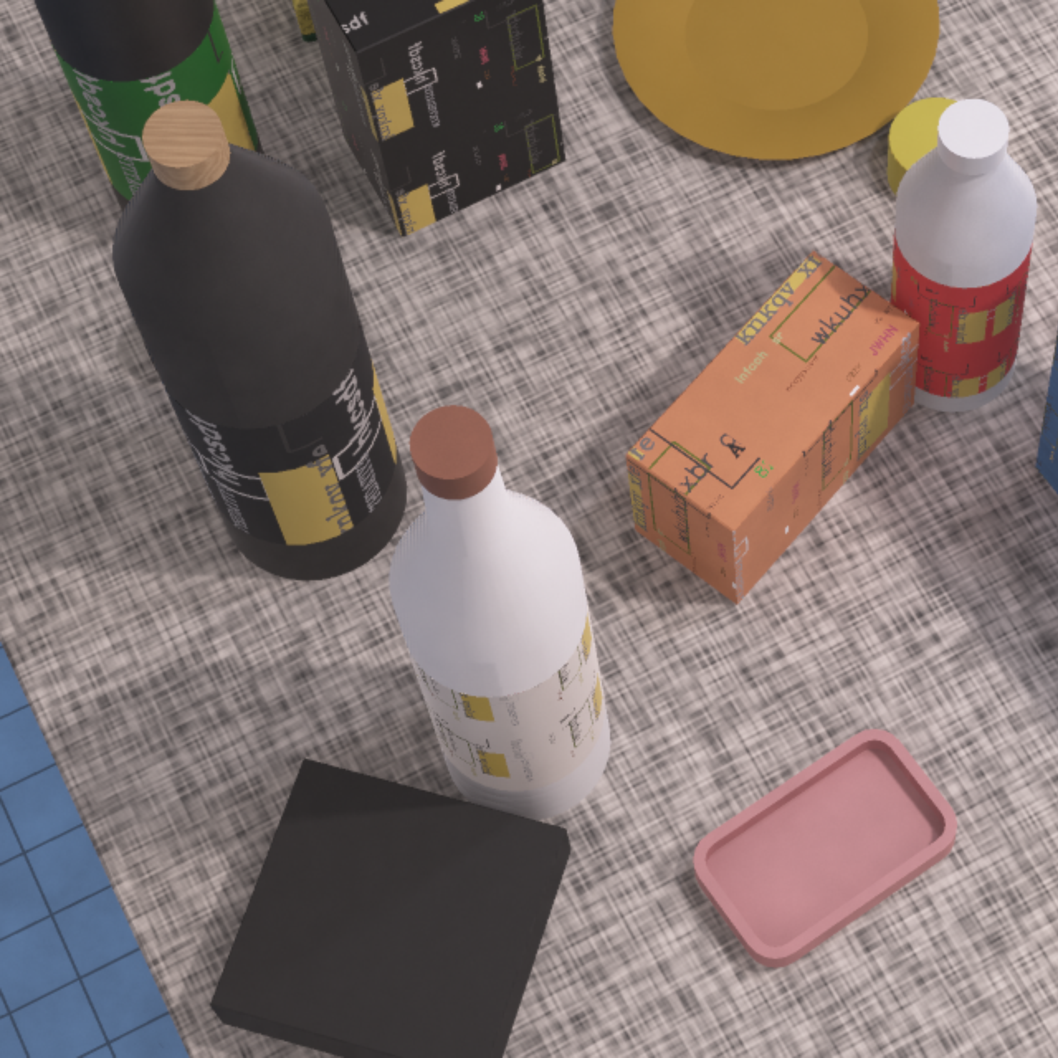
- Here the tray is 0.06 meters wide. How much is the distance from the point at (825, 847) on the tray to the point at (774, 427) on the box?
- About 0.17 meters
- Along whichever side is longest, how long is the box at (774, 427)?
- About 0.14 meters
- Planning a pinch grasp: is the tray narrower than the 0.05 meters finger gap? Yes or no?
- No
